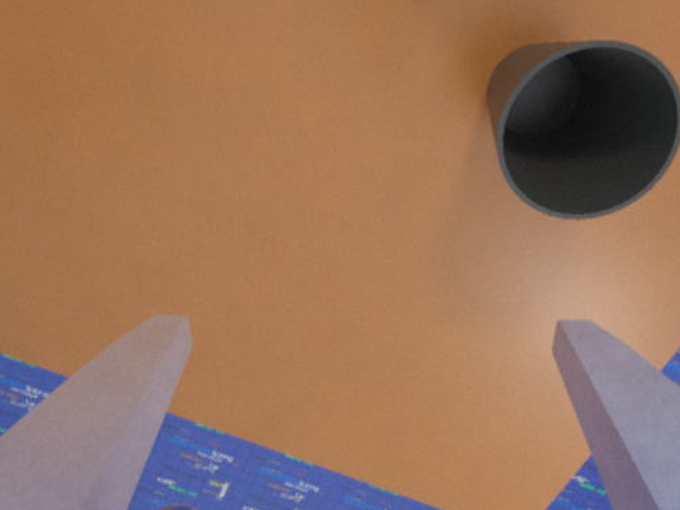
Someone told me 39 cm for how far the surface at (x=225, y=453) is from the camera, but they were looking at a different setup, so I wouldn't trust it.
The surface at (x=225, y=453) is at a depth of 158.5 cm.
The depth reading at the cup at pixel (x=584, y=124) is 36.2 cm.
